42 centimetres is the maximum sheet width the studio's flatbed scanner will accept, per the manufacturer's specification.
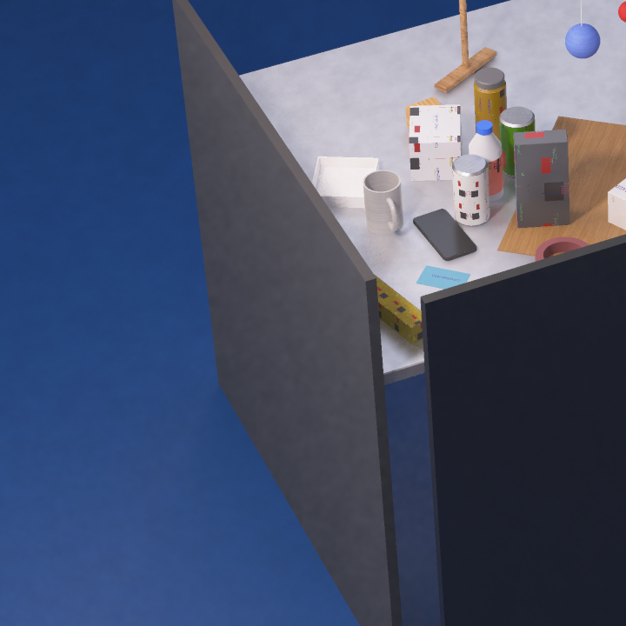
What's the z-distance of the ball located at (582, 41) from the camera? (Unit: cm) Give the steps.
True size: about 6.4 cm
Opposite edges: (565, 41), (599, 41)
Size in the image = 599 - 565 = 34 px
Focal length: about 2980 px
Depth = focal length * true size / size in the image = 2980 * 6.4 / 34 = 560.9 cm
